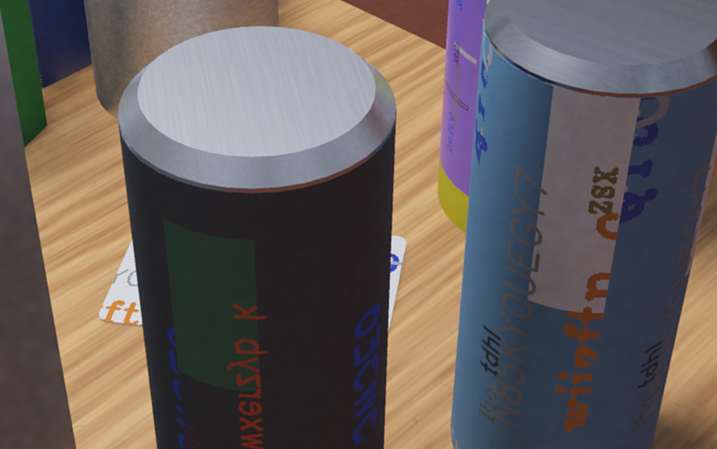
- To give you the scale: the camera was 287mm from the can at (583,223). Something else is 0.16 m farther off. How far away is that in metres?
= 0.447
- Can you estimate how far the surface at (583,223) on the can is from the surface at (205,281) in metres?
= 0.083
